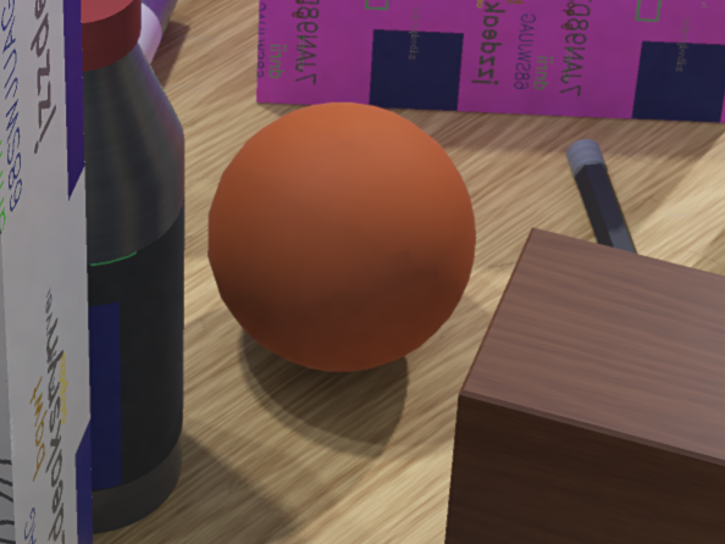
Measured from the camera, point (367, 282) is 725 mm away.
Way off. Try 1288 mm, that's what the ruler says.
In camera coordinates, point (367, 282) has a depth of 1288 mm.
